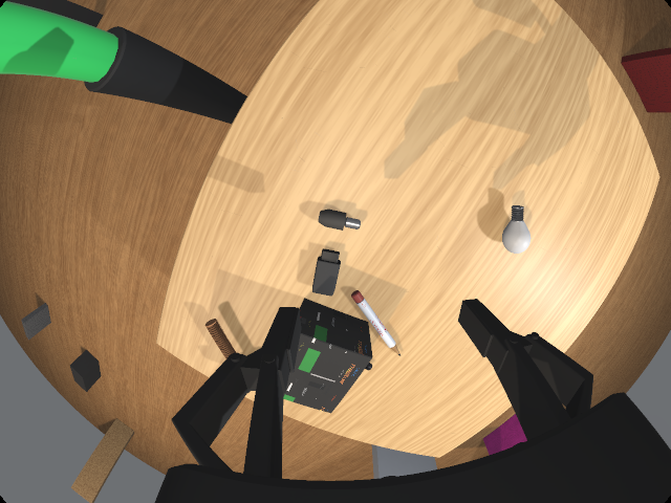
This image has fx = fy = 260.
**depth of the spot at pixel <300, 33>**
177 mm.

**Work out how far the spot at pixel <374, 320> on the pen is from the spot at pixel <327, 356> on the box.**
68 mm.

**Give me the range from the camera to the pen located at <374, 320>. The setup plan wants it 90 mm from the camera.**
258 mm.

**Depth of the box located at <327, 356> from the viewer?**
216 mm.

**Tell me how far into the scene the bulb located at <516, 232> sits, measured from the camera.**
205 mm.

